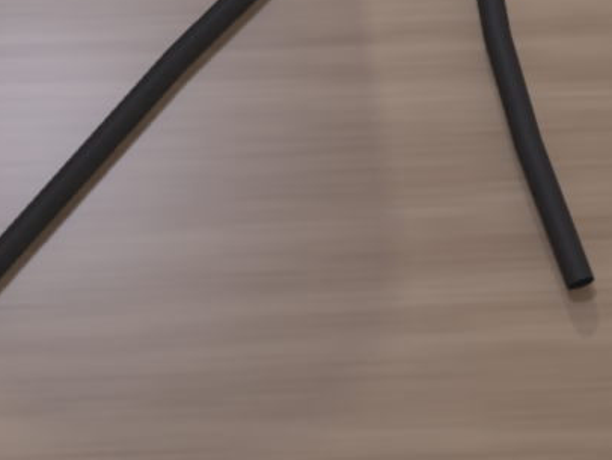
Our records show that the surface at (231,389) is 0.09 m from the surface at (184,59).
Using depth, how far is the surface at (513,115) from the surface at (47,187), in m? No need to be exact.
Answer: 0.12 m
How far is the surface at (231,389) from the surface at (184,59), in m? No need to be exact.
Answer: 0.09 m
